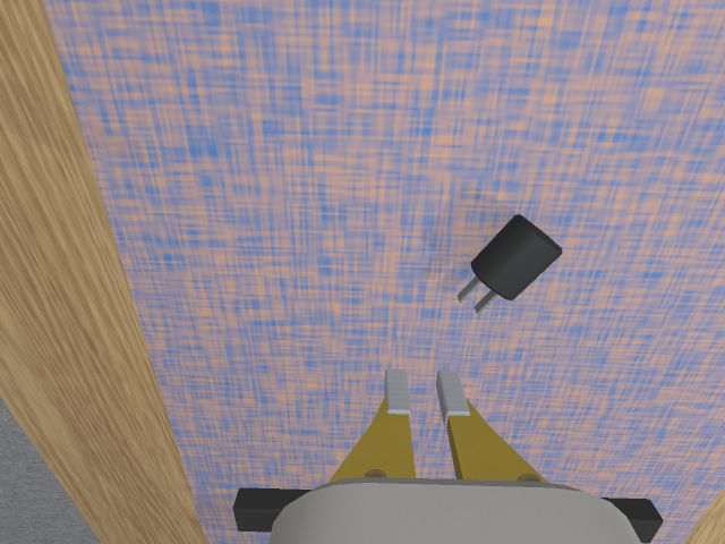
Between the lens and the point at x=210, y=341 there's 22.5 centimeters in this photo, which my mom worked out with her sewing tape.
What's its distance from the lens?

22.5 centimeters

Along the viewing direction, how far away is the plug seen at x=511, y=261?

17.2 centimeters

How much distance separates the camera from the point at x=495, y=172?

17.7 centimeters

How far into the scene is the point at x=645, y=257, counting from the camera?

19.5 centimeters

